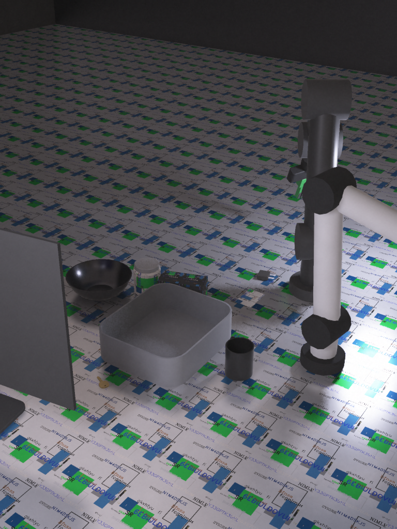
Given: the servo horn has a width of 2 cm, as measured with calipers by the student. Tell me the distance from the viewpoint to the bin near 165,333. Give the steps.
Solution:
Actual size: about 29.1 cm
Edge pixels: (110, 315), (217, 352)
Size in pixels = sqrt((217 - 110)^2 + (352 - 315)^2) = 113 px
Focal length: about 700 px
Depth = focal length * actual size / size in pixels = 700 * 29.1 / 113 = 180.3 cm
